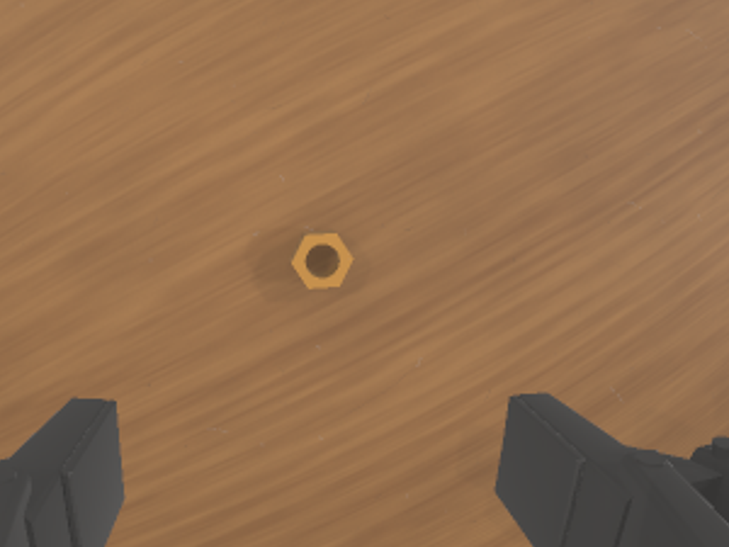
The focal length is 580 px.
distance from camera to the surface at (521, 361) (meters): 0.239
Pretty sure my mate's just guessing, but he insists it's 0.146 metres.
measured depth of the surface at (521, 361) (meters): 0.239
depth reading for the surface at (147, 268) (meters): 0.204
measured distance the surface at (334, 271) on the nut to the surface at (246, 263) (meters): 0.032
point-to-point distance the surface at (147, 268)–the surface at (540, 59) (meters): 0.175
